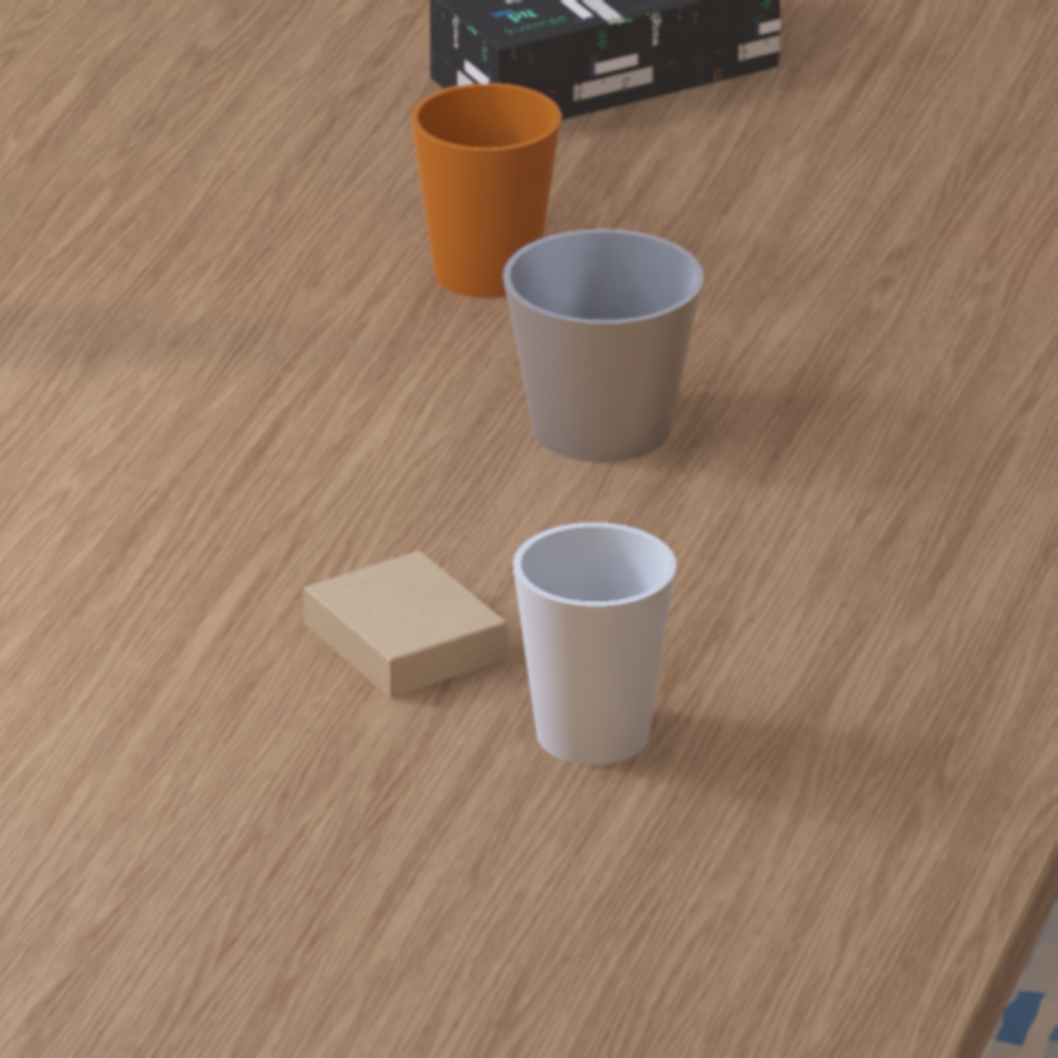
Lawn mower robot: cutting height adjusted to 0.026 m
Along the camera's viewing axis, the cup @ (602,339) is 2.83 m out.
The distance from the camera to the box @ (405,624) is 2.72 m.
